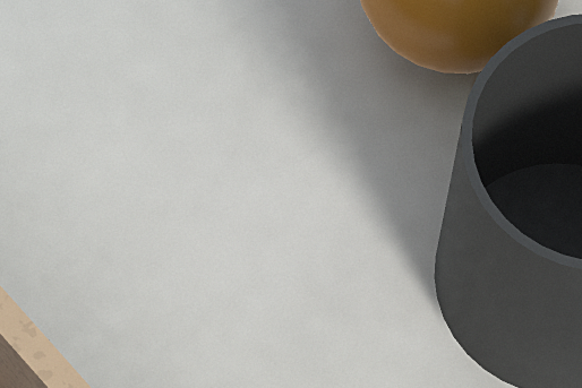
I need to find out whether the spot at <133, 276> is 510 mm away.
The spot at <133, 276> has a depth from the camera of 1012 mm.
